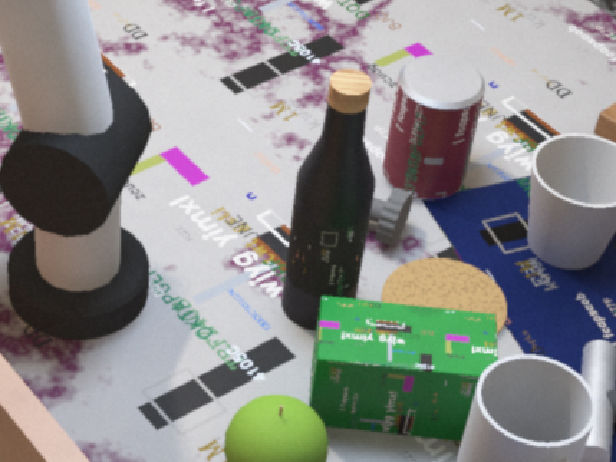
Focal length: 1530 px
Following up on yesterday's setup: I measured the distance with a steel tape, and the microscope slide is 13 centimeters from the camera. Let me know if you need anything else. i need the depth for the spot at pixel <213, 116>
approximately 143 centimeters
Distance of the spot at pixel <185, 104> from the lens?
approximately 144 centimeters
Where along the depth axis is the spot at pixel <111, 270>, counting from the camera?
approximately 120 centimeters
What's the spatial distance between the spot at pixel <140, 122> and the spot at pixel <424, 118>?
approximately 27 centimeters
